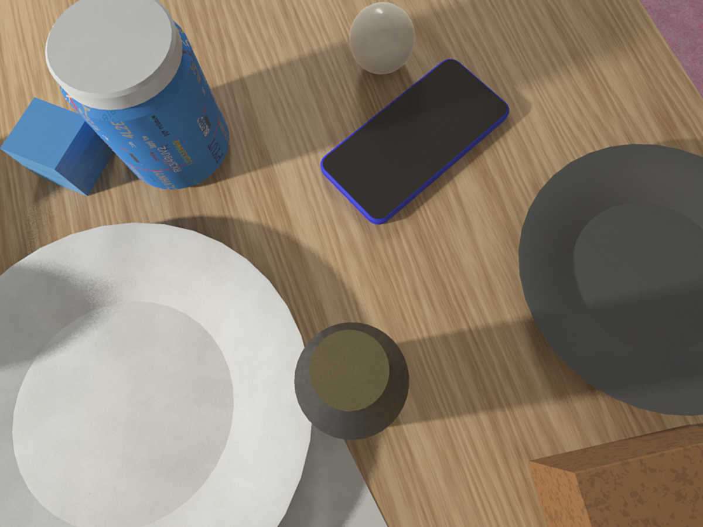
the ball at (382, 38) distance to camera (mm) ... 386
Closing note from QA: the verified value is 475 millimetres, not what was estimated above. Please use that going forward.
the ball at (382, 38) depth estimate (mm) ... 475
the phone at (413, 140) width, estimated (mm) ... 90
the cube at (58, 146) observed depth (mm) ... 450
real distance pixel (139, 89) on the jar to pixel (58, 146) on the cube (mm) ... 144
